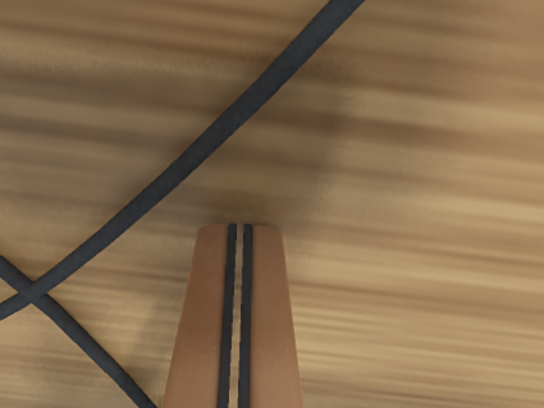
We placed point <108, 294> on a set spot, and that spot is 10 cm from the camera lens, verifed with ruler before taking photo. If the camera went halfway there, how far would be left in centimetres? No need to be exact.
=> That would be 5 cm.
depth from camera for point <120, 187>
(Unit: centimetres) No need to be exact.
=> The z-distance from the camera to point <120, 187> is 8 cm.
